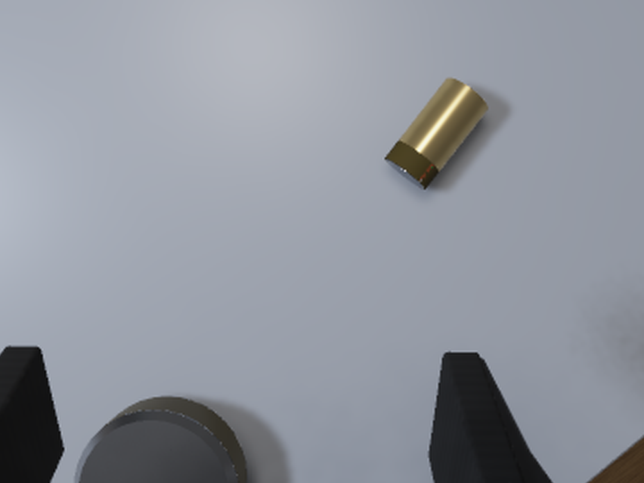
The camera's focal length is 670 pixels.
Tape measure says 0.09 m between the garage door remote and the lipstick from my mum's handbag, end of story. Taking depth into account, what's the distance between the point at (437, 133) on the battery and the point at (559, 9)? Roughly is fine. 0.09 m
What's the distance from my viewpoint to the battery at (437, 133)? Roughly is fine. 0.32 m
